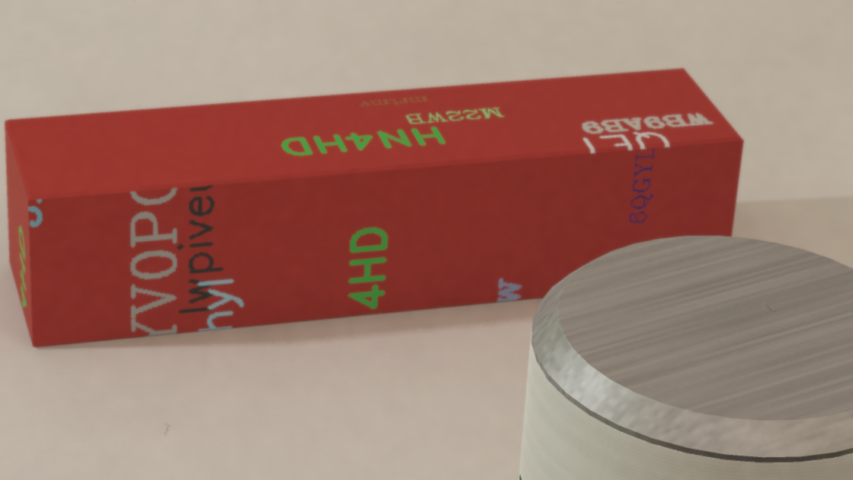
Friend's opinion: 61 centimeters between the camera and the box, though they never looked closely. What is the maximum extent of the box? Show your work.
Distance ~ 65.3 cm
Edges: (8, 234), (739, 178)
Apparent size = sqrt((739 - 8)**2 + (234 - 178)**2) = 733 px
Focal length ~ 2580 px
Actual size = distance * apparent size / focal length = 65.3 * 733 / 2580 = 18.6 cm
